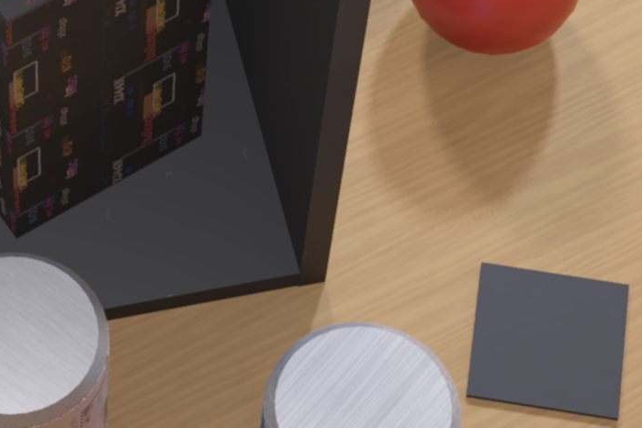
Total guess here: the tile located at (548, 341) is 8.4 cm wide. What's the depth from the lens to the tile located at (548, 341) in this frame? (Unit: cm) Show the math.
True span: about 6.3 cm
Edge pixels: (474, 329), (622, 352)
Span in the image = sqrt((622 - 474)^2 + (352 - 329)^2) = 150 px
Focal length: about 2700 px
Distance from the camera = focal length * true span / span in the image = 2700 * 6.3 / 150 = 113.4 cm
